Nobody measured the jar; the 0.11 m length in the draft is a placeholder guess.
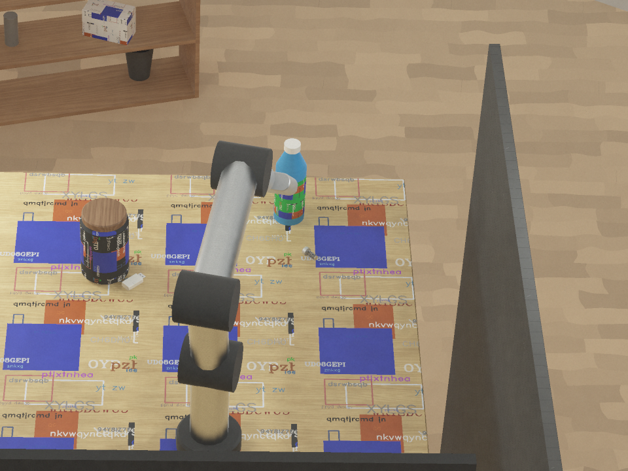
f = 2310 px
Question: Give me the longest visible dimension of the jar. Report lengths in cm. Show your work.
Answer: Depth: about 409.8 cm
Endpoints: (103, 197), (105, 284)
Span in pixels = sqrt((105 - 103)^2 + (284 - 197)^2) = 87 px
True span = depth * span in pixels / focal length = 409.8 * 87 / 2310 = 15.4 cm
